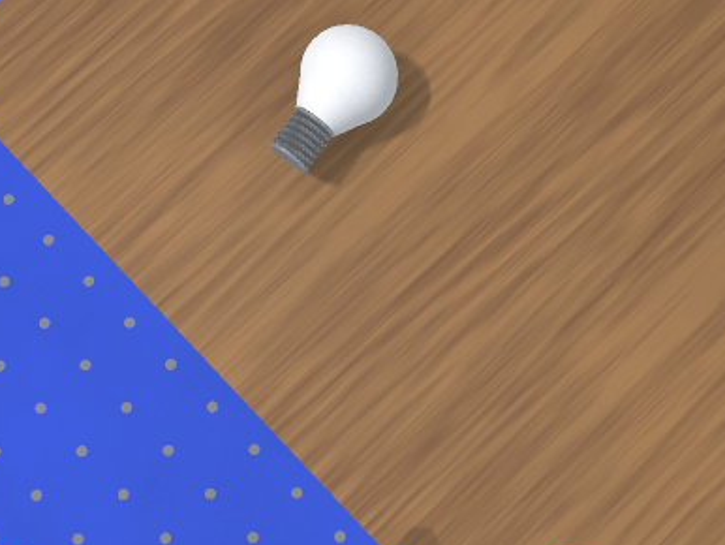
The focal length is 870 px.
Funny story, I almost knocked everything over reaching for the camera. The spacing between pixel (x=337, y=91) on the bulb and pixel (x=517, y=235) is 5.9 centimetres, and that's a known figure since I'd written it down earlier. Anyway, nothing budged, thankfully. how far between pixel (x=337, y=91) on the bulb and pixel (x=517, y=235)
You said it's 5.9 centimetres.

